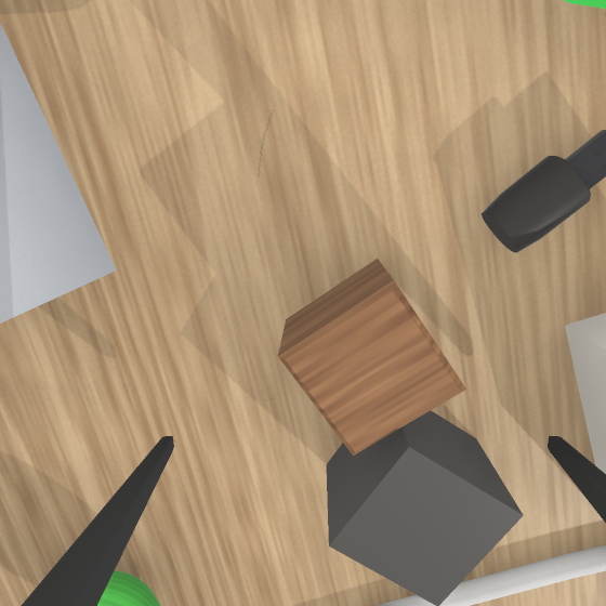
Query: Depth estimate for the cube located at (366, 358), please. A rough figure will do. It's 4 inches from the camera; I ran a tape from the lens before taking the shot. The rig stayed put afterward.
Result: 4 inches
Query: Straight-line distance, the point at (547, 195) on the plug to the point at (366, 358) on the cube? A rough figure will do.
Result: roughly 2 inches
